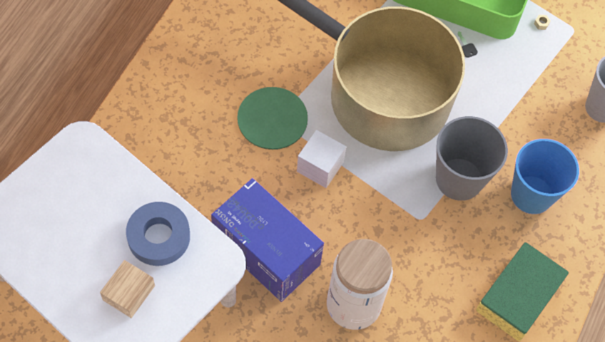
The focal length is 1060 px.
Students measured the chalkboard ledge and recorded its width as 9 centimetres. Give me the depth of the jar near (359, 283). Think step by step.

Real span ≈ 6.5 cm
Edge pixels: (332, 275), (386, 293)
Apparent span = √((386 - 332)² + (293 - 275)²) = 57 px
Depth = focal length · real span / apparent span = 1060 · 6.5 / 57 = 120.9 cm
